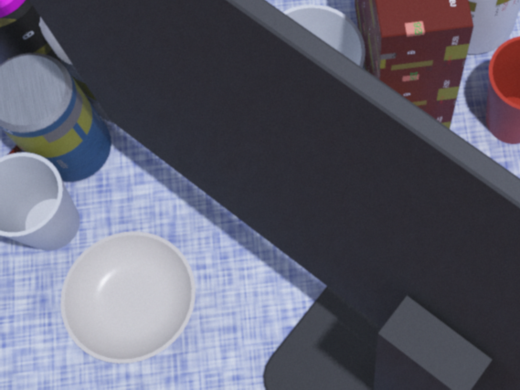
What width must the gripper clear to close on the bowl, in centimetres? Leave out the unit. 10.7
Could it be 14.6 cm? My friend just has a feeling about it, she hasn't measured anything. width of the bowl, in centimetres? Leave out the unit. 10.7
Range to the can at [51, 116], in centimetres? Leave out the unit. 68.1
